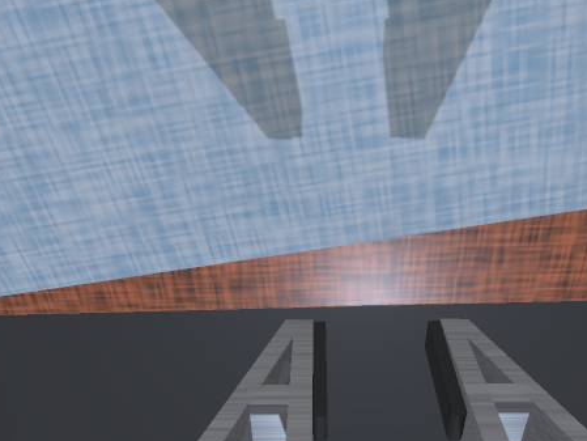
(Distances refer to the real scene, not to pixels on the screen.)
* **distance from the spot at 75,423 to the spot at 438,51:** 119 cm
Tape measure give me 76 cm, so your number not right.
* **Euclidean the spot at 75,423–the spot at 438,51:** 76 cm
